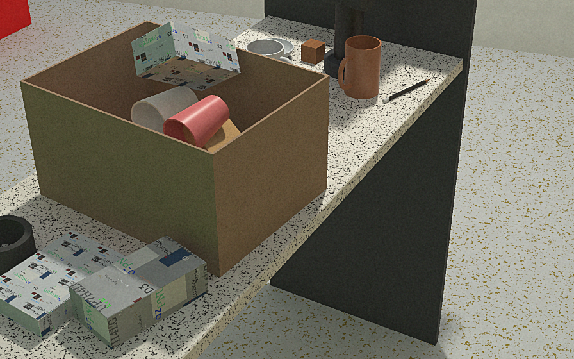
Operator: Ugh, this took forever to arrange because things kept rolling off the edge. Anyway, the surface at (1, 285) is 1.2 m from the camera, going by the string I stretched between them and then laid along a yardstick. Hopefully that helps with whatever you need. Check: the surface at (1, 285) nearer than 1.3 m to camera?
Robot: Yes.
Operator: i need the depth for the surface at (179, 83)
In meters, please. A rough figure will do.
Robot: 1.4 m.
